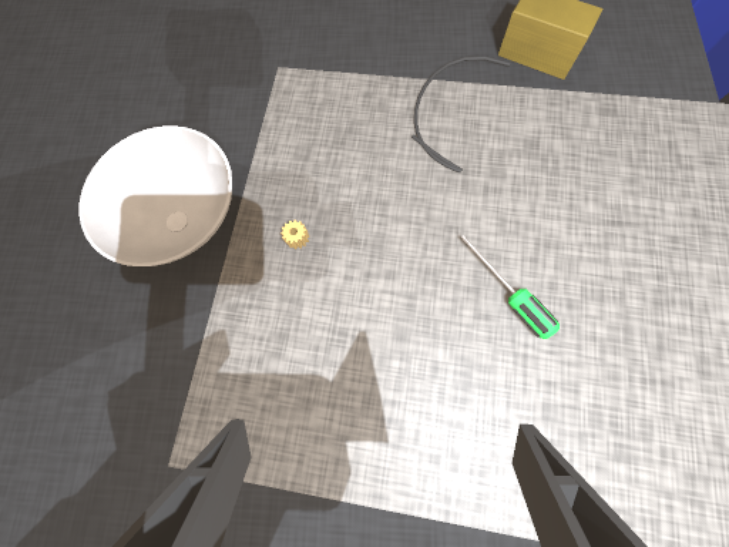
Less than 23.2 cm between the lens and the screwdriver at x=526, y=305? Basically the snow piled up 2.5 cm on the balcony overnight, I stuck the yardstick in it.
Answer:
No.
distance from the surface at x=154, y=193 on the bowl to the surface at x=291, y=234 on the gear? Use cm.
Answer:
15.6 cm.
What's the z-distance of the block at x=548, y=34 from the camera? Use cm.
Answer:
36.2 cm.
